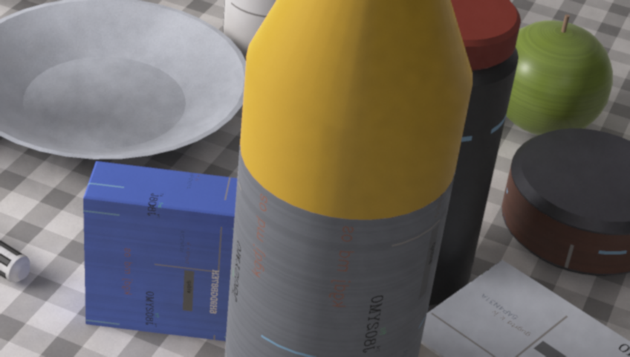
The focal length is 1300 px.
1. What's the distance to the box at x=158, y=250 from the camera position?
22 in
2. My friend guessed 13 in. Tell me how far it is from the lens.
22 in
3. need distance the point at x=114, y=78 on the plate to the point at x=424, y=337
11 in
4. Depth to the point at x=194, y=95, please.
29 in
